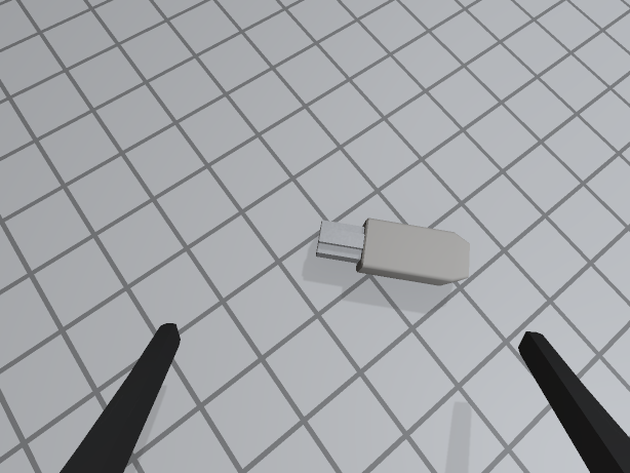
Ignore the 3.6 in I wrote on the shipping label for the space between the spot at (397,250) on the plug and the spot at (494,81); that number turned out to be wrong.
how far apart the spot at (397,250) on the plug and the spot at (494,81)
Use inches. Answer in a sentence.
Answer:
In the real scene, the spot at (397,250) on the plug and the spot at (494,81) are separated by 3.8 in, point to point.
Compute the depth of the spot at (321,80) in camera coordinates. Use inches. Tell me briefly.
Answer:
The spot at (321,80) is at a depth of 5.6 in.
